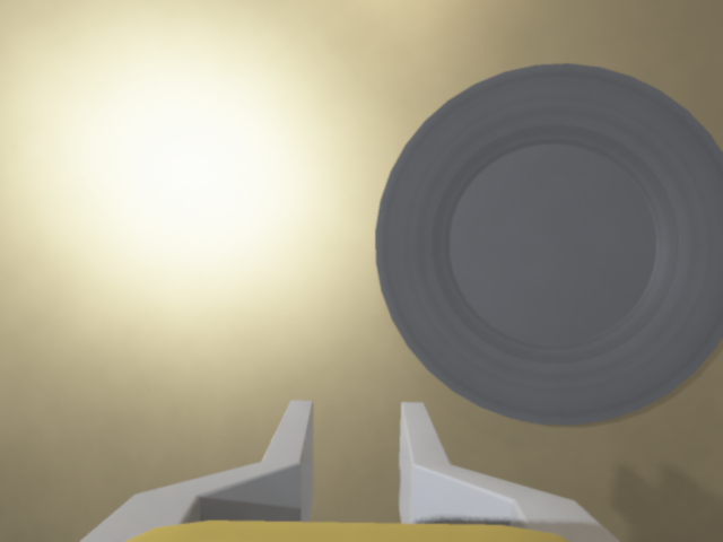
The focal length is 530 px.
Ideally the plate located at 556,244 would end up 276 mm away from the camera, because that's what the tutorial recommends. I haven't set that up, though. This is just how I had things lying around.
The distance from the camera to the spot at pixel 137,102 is 377 mm.
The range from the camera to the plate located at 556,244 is 342 mm.
